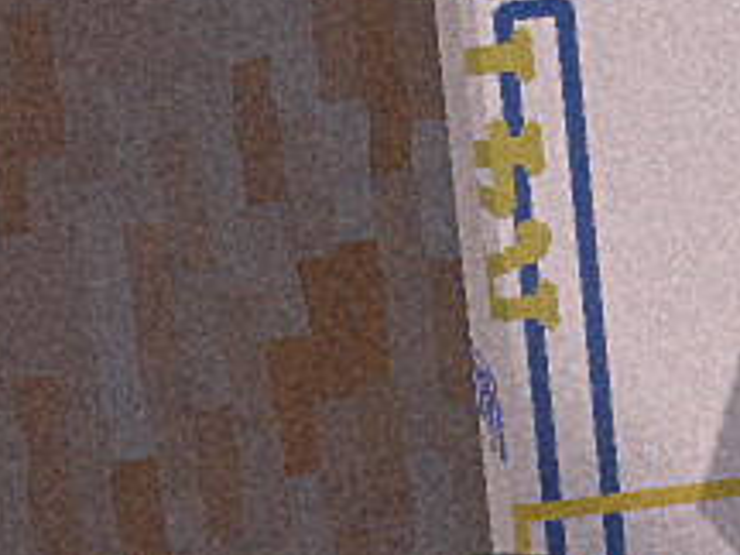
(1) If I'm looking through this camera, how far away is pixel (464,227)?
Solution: 212 millimeters.
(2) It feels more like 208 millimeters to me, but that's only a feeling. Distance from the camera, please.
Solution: 212 millimeters.
